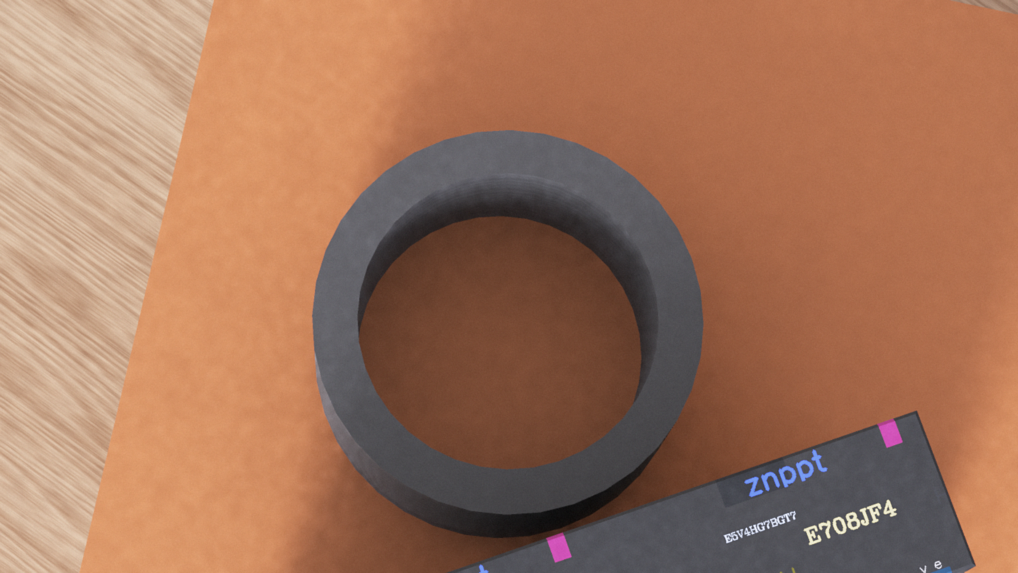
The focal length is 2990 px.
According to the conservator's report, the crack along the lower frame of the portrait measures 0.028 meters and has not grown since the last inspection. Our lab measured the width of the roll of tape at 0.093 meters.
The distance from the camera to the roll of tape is 0.74 meters.
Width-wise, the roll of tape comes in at 0.093 meters.
